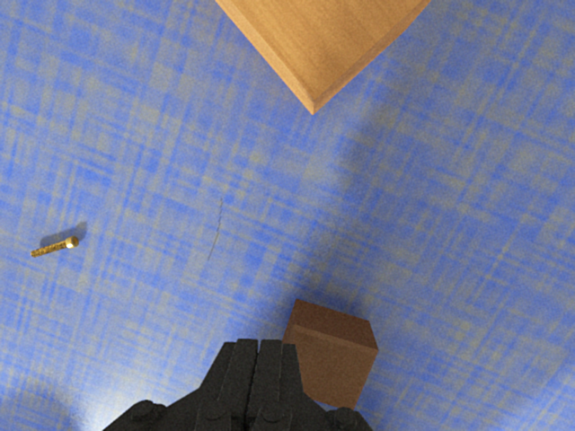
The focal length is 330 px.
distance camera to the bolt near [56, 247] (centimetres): 13
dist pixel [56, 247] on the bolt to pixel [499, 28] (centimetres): 18
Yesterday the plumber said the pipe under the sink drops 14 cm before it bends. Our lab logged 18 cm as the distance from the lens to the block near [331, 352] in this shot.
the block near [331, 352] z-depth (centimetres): 18
